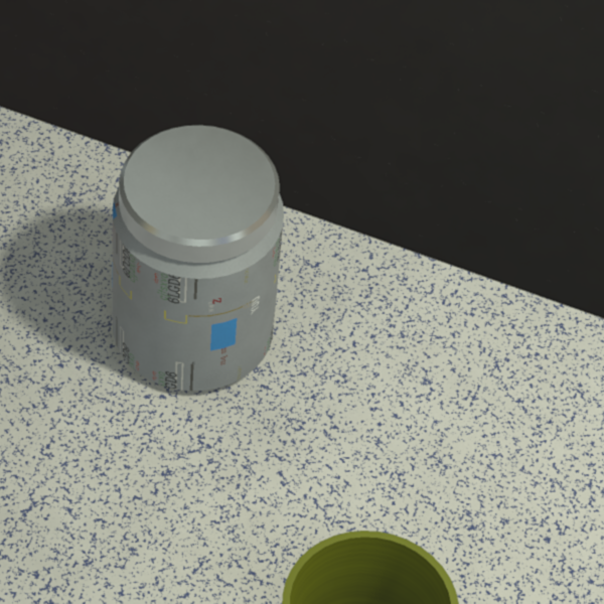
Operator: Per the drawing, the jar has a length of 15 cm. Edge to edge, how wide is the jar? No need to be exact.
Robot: The width across the jar works out to 9 cm.
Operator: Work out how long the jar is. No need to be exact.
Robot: The longest visible dimension of the jar is 15 cm.
